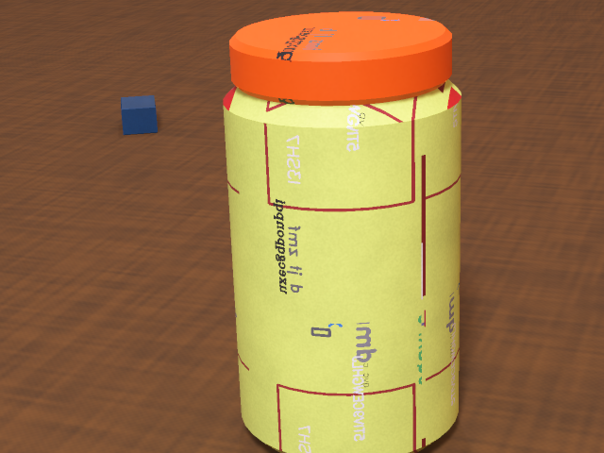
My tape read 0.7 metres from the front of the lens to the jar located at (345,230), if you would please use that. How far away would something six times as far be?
4.2 metres.
